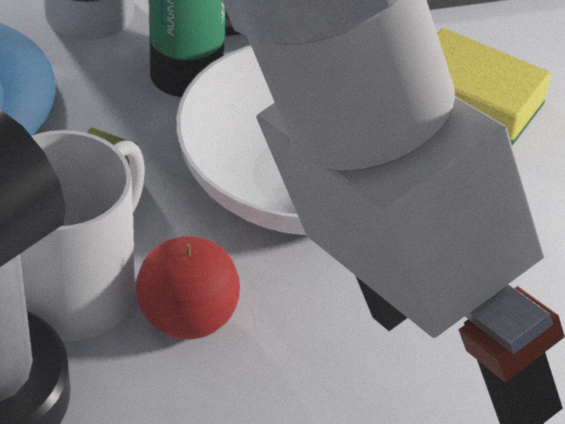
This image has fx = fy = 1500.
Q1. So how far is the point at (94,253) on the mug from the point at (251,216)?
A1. approximately 134 millimeters

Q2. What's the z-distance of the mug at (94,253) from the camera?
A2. approximately 969 millimeters

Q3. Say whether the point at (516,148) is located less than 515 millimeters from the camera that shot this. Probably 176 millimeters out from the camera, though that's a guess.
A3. no

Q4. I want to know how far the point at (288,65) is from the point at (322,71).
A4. approximately 11 millimeters

